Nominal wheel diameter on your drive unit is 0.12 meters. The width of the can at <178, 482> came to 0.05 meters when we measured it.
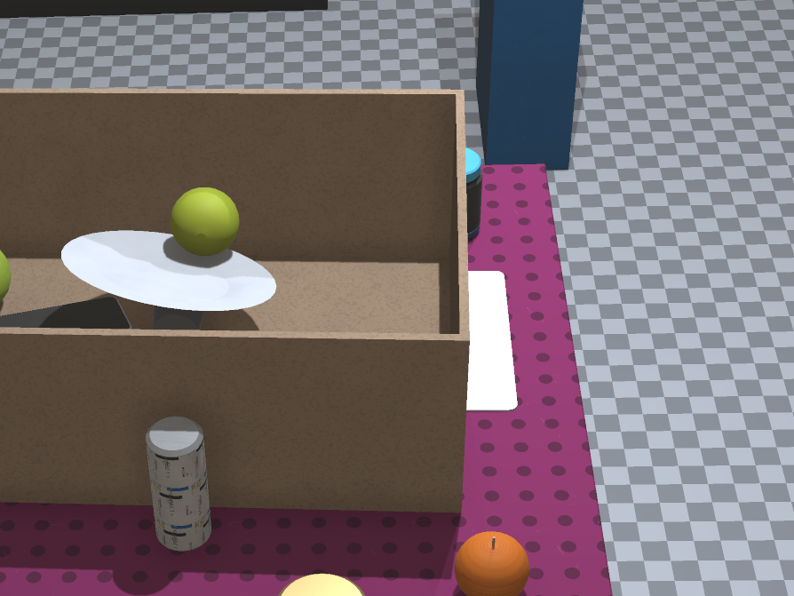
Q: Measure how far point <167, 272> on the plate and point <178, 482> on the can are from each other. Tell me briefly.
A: Straight line: 0.31 meters.
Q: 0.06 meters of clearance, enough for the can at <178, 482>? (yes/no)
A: Yes.
